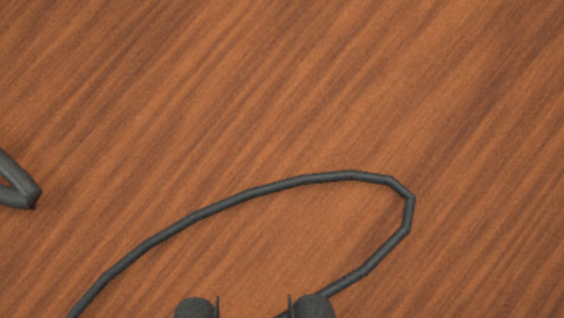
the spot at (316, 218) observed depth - 146mm
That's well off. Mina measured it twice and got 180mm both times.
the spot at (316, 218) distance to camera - 180mm
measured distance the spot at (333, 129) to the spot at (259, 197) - 43mm
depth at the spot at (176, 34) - 201mm
